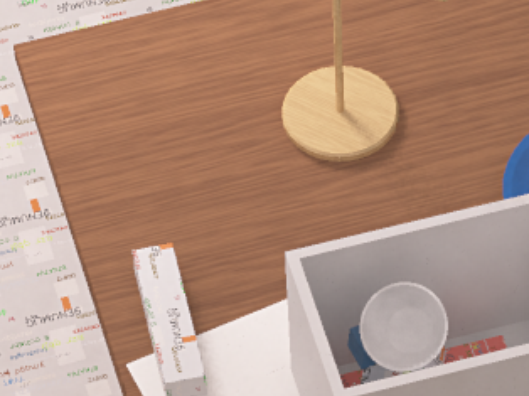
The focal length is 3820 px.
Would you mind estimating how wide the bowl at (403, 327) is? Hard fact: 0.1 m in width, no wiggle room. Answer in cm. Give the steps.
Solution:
Real size = 10.0 cm, as given
No estimate is needed, so the answer is 10.0 cm.
